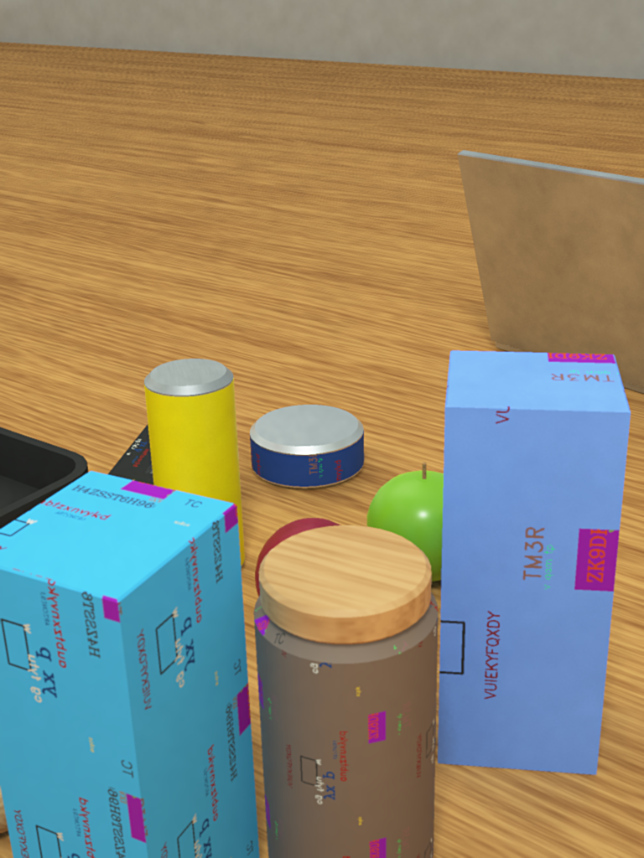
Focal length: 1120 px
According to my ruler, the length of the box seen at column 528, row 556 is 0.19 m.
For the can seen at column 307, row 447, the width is 0.08 m.
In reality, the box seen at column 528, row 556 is 0.07 m wide.
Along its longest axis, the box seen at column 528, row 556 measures 0.19 m.
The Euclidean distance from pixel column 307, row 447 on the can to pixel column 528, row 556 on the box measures 0.31 m.
